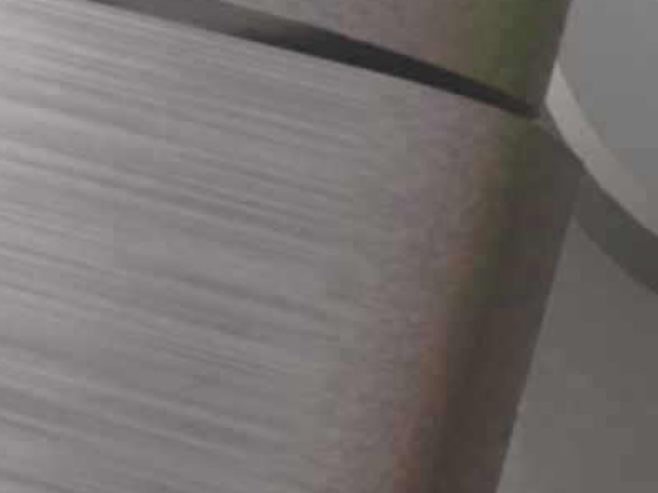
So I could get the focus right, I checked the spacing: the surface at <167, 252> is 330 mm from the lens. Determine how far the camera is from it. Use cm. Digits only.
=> 33
